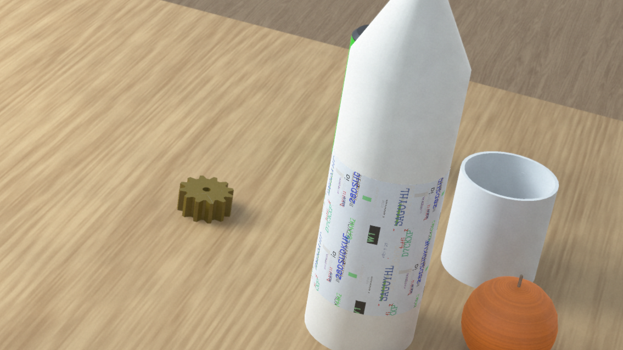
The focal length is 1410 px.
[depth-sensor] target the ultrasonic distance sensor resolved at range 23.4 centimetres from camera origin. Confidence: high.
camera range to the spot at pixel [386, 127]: 98.7 centimetres.
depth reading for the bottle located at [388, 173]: 100.3 centimetres.
